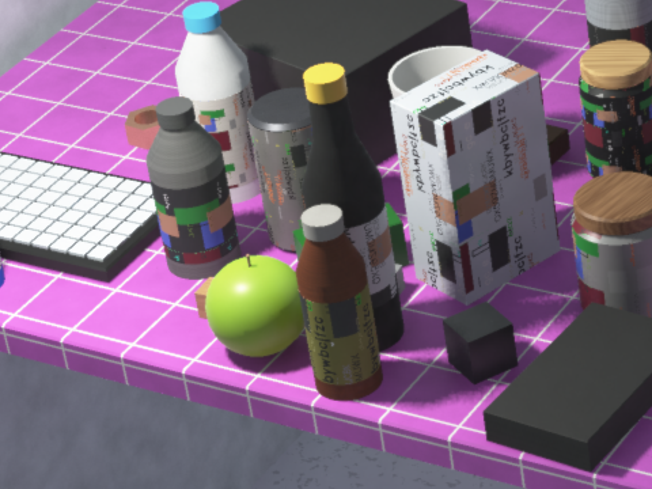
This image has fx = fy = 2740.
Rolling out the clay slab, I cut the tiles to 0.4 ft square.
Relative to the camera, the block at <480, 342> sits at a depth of 6.7 ft.
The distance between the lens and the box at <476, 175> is 6.8 ft.
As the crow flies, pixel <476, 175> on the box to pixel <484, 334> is 0.4 ft.
